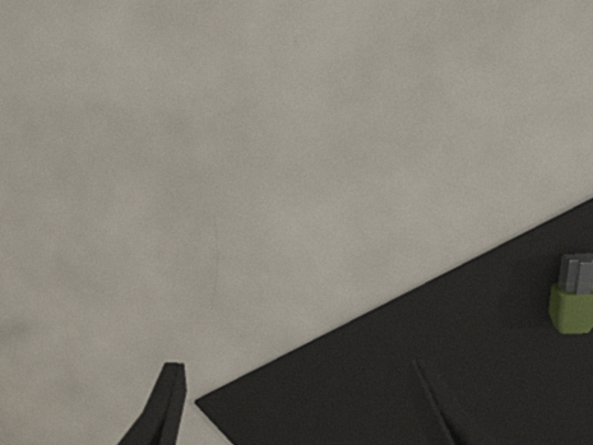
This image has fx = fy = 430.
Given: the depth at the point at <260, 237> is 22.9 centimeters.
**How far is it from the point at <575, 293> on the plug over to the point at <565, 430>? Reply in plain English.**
The 3D distance between the point at <575, 293> on the plug and the point at <565, 430> comes to 9.7 centimeters.

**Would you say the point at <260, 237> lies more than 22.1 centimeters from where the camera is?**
Yes

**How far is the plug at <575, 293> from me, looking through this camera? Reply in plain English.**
The distance from the camera to the plug at <575, 293> is 20.8 centimeters.

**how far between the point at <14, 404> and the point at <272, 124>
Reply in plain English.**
The segment joining the point at <14, 404> and the point at <272, 124> has a length of 27.3 centimeters.

